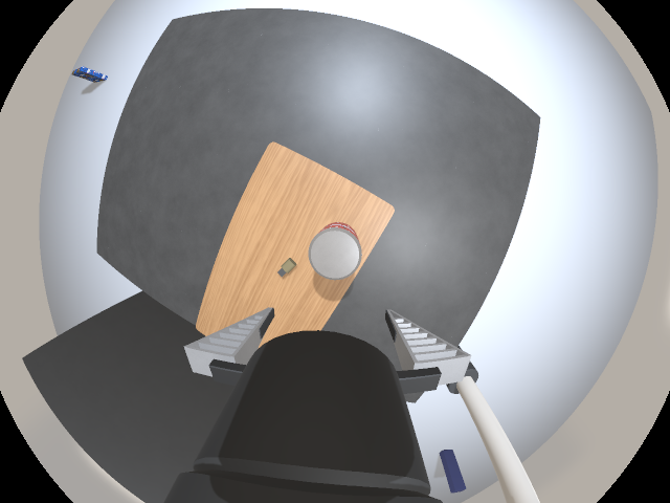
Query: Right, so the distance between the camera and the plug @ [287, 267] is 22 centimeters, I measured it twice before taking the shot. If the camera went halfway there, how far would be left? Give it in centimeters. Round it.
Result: It works out to 11 centimeters.
